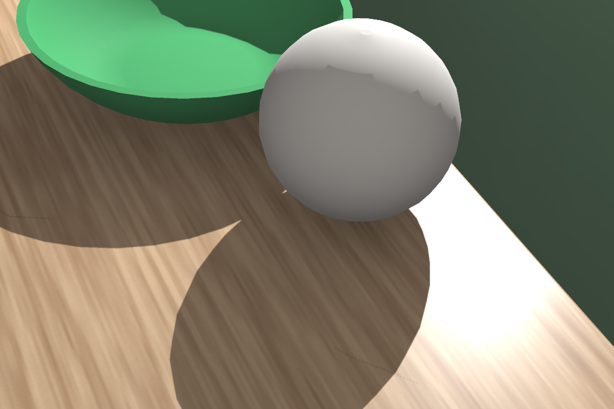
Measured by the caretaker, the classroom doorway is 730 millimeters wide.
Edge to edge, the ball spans 55 millimeters.
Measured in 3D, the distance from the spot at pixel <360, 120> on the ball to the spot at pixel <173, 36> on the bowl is 130 millimeters.
